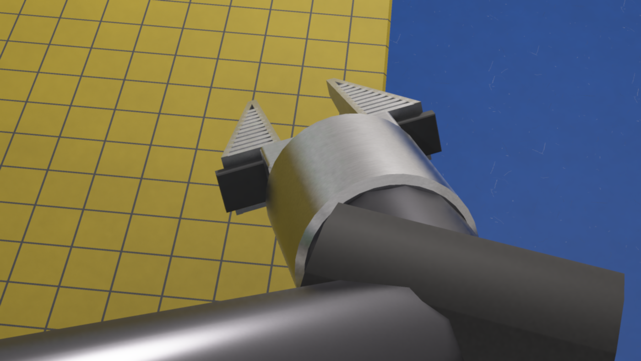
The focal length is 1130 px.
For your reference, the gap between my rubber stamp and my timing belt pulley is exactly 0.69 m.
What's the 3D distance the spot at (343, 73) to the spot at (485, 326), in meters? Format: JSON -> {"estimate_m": 0.436}
